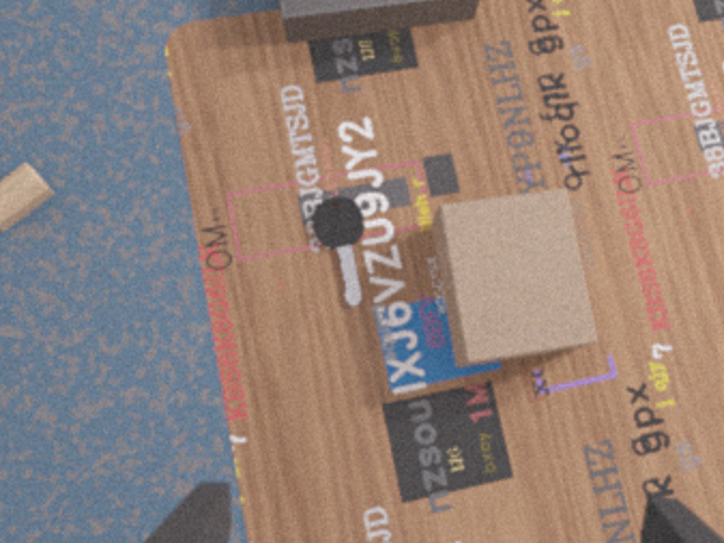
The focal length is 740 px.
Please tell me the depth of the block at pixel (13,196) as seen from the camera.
Somewhere near 345 mm.

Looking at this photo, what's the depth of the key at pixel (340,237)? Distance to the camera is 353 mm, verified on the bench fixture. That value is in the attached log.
That's given as 353 mm.

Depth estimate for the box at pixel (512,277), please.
324 mm.

